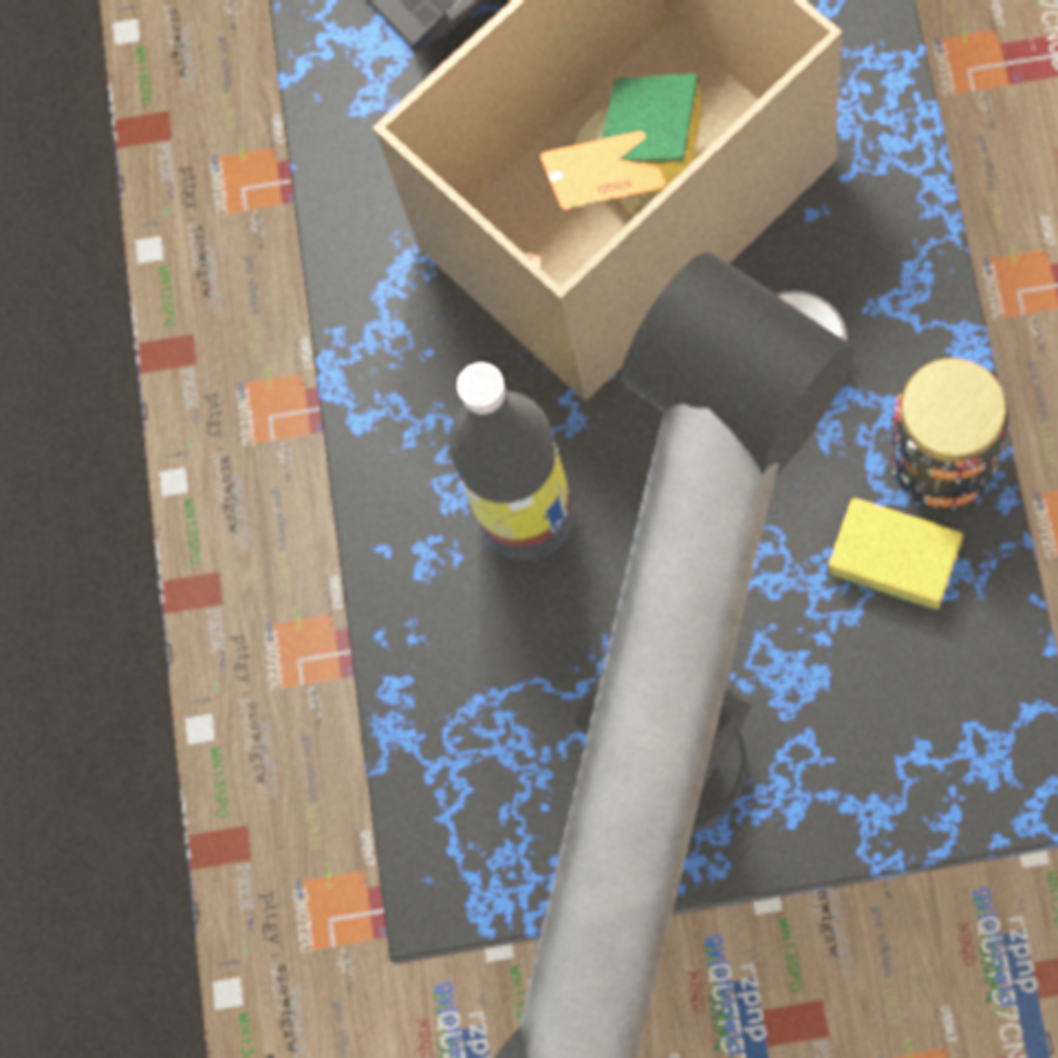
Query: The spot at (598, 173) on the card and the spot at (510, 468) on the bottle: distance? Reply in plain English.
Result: I'd say 0.9 feet.
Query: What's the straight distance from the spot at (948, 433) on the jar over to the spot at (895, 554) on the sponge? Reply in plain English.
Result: Around 0.4 feet.
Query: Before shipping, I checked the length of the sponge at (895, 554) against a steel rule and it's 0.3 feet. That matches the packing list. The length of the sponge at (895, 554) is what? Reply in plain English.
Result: 0.3 feet.
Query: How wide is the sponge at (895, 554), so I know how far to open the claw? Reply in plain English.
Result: 0.2 feet
